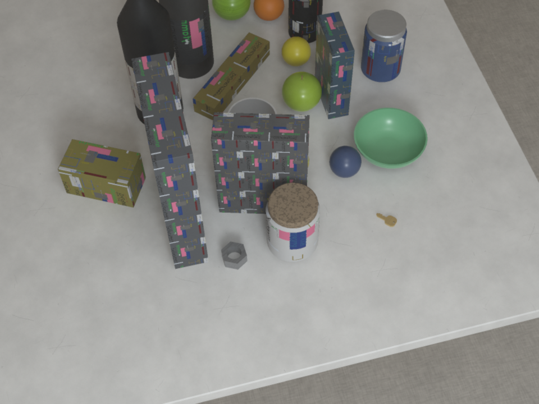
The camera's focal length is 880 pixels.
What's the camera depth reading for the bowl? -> 1.6 m.
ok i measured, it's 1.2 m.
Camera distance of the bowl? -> 1.2 m.
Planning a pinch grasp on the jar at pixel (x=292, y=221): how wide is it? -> 0.06 m.
